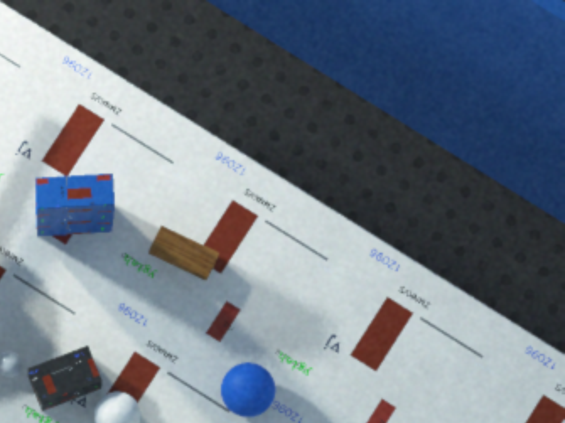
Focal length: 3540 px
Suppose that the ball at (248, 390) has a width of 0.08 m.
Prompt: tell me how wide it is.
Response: 0.08 m

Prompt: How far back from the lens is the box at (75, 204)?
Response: Approx. 5.32 m

